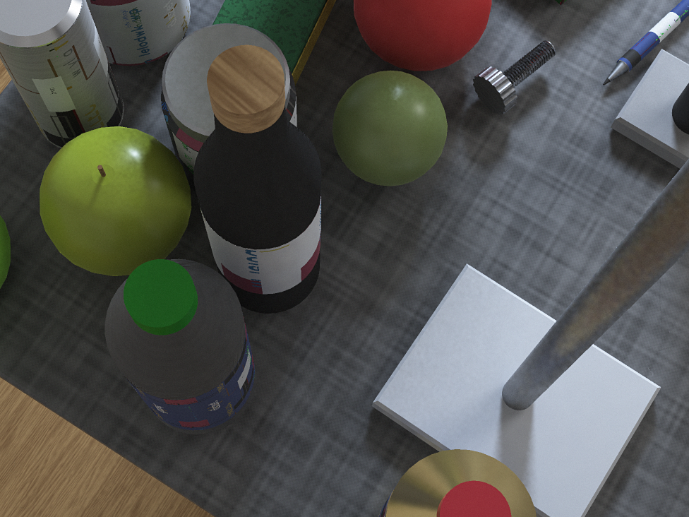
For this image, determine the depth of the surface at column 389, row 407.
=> 597 mm
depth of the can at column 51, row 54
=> 544 mm
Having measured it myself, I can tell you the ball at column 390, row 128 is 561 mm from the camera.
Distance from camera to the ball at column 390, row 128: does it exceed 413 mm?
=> Yes
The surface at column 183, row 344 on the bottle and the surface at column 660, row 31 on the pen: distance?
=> 362 mm
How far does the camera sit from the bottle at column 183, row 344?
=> 445 mm
